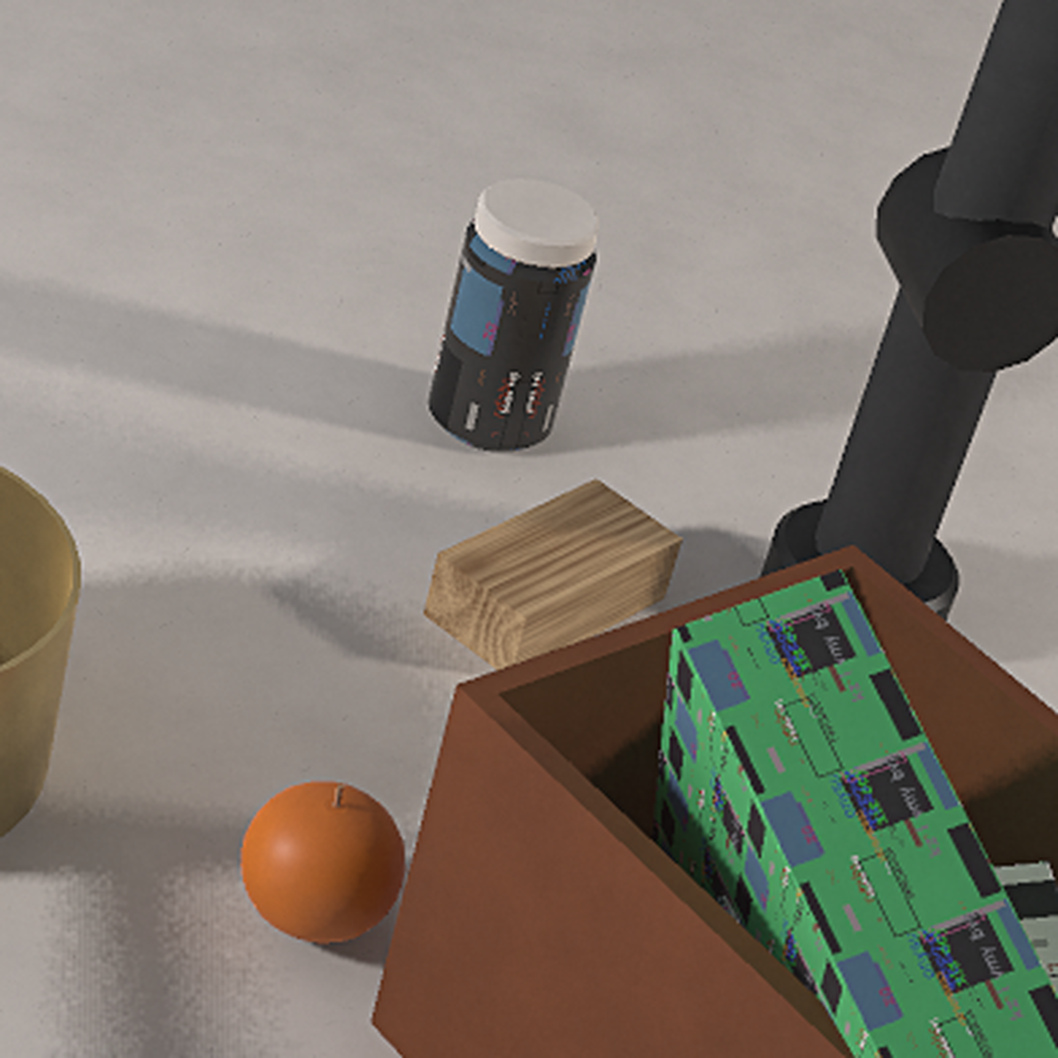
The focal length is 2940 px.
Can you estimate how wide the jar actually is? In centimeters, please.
6.1 cm.

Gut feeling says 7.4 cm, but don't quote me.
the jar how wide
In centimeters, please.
6.1 cm.

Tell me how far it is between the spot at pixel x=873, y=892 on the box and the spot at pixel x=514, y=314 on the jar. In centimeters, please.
54.5 cm.

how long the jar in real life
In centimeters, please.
12.8 cm.

